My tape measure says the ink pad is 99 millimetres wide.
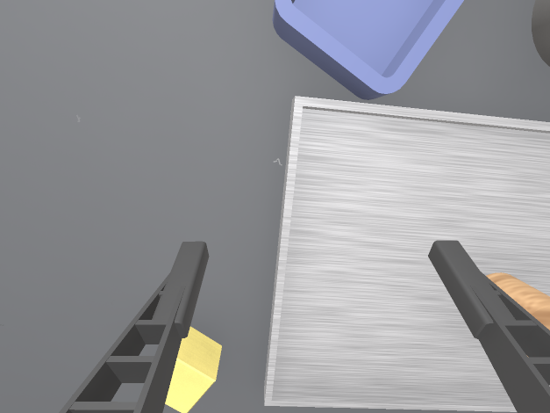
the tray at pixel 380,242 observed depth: 175 millimetres.
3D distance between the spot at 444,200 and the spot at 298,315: 113 millimetres.
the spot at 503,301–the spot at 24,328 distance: 252 millimetres.
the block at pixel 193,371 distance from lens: 159 millimetres.
